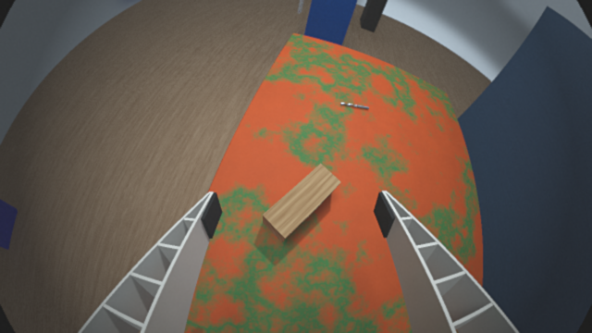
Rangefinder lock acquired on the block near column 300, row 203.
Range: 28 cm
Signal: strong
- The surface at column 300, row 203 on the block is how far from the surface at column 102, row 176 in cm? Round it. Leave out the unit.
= 158
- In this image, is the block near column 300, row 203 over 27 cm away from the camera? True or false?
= True
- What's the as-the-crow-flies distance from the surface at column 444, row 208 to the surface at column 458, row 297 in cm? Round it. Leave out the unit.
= 39
